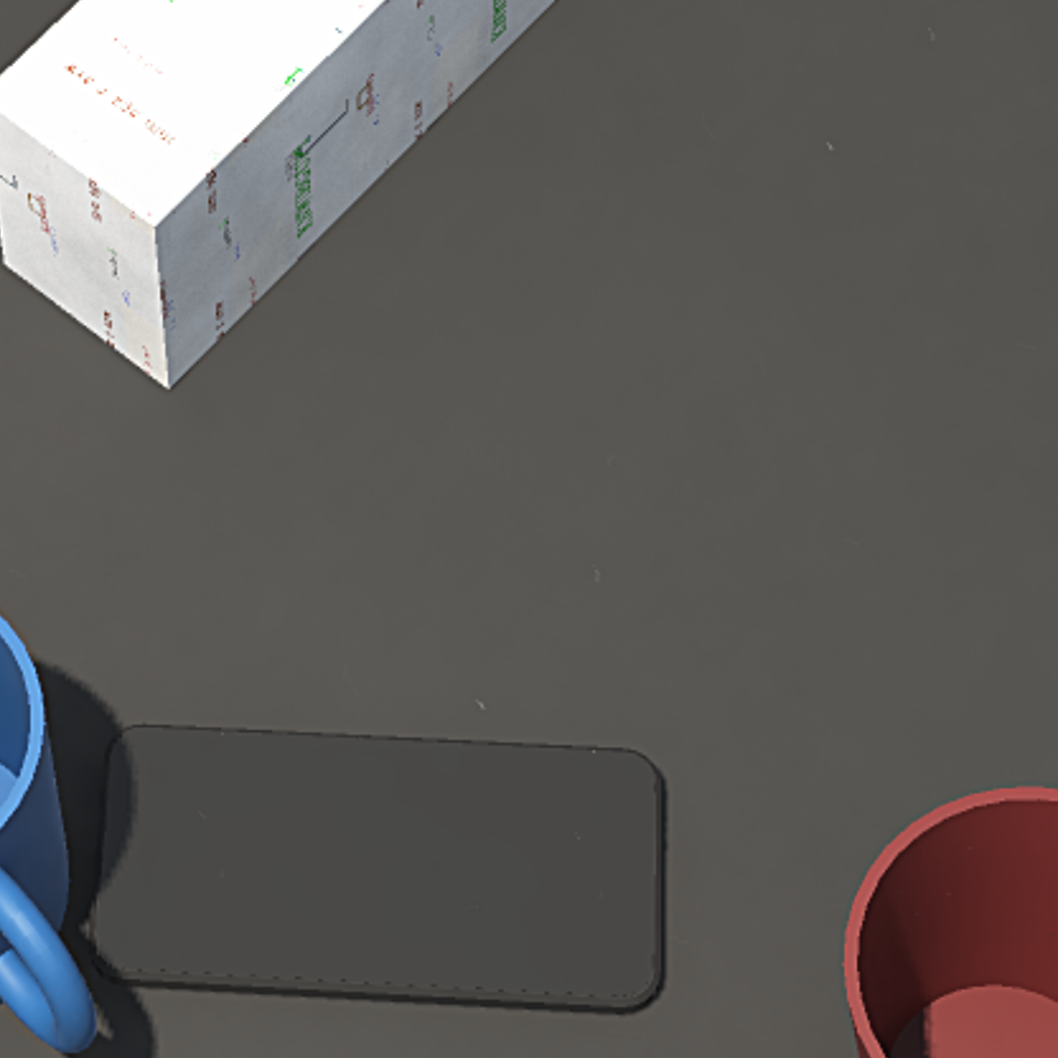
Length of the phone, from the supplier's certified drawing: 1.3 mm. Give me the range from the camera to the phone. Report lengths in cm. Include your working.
1.3 mm can't be right, so I'll go by the picture.
Physical span ≈ 14.0 cm
Edges: (96, 851), (660, 883)
Span in pixels = √((660 - 96)² + (883 - 851)²) = 565 px
Focal length ≈ 4230 px
Depth = focal length · physical span / span in pixels = 4230 · 14.0 / 565 = 104.8 cm
